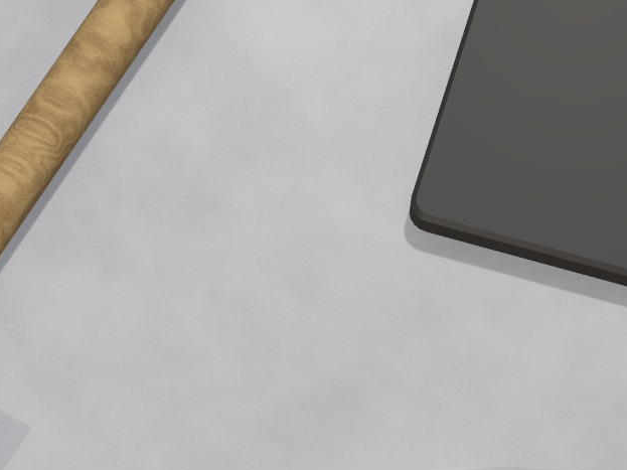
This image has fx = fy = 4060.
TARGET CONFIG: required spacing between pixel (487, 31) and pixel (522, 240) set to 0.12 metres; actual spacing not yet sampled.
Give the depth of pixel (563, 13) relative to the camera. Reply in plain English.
The camera sees pixel (563, 13) at a depth of 1.59 metres.
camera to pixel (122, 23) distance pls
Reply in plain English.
The distance between the lens and pixel (122, 23) is 1.57 metres.
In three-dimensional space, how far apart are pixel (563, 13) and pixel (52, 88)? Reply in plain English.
The direct distance between pixel (563, 13) and pixel (52, 88) works out to 0.2 metres.
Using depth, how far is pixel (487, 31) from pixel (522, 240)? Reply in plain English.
Straight-line distance, pixel (487, 31) to pixel (522, 240): 0.09 metres.
